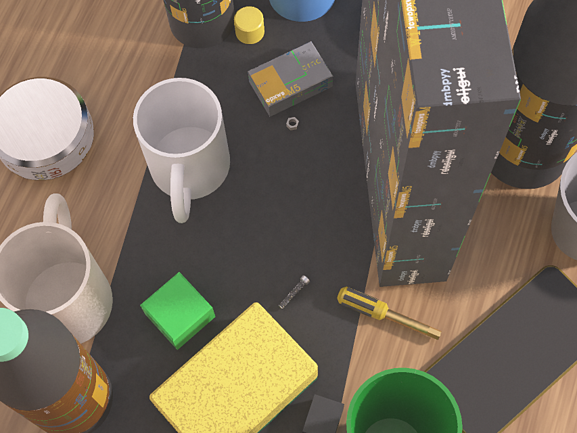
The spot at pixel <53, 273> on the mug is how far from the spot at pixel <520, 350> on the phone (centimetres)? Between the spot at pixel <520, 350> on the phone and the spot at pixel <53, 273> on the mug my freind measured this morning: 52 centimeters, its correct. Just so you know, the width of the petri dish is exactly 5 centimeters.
52 centimeters
